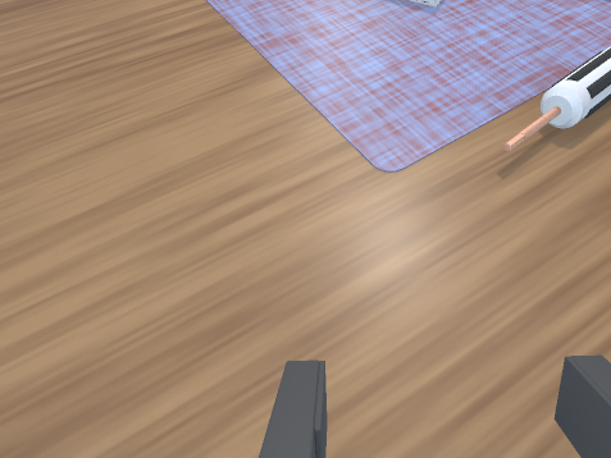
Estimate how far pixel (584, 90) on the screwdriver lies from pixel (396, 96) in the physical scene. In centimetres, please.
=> 8.6 cm.
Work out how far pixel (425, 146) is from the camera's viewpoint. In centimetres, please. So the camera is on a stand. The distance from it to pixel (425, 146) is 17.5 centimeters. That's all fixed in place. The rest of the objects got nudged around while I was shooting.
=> 17.5 cm.
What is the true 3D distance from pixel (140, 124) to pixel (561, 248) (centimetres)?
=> 18.1 cm.
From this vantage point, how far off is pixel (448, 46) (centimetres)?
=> 21.5 cm.
